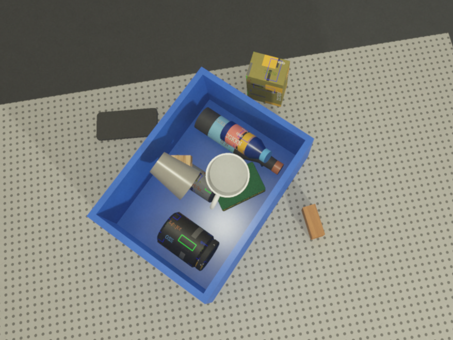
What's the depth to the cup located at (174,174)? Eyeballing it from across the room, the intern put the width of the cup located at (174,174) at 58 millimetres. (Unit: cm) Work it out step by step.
True size: about 5.9 cm
Opposite edges: (165, 185), (182, 162)
Size in the image = sqrt((182 - 165)^2 + (185 - 162)^2) = 29 px
Focal length: about 540 px
Depth = focal length * true size / size in the image = 540 * 5.9 / 29 = 109.9 cm
